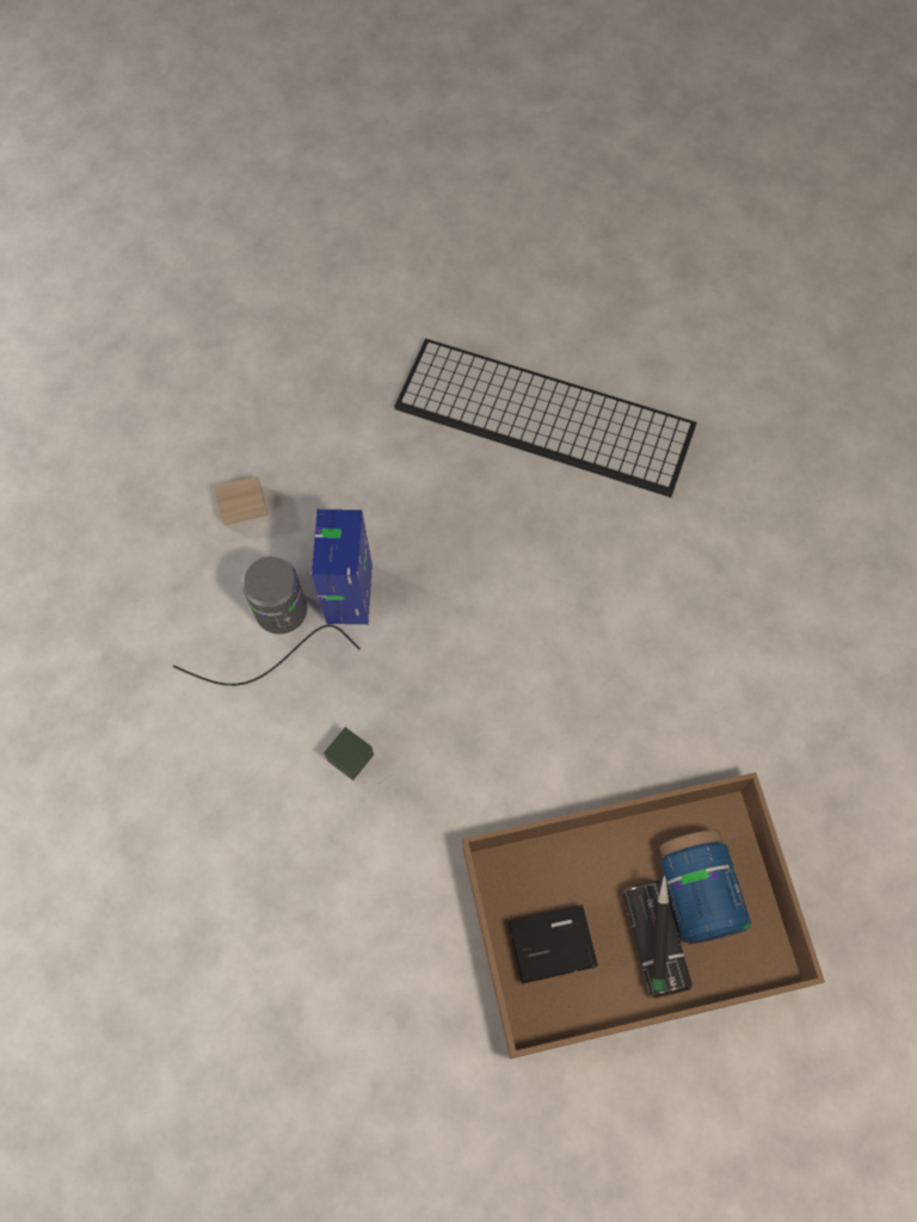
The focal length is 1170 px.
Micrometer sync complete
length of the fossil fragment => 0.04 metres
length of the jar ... 0.13 metres
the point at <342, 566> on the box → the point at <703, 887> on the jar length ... 0.59 metres
